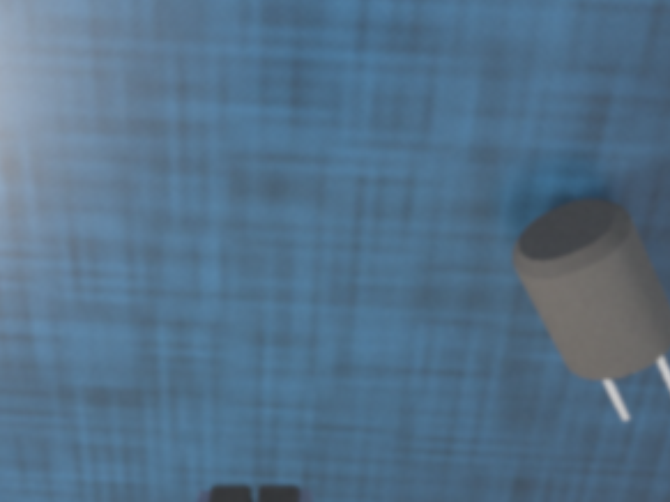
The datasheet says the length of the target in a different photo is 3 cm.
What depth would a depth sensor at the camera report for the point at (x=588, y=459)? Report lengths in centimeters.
23.8 cm.

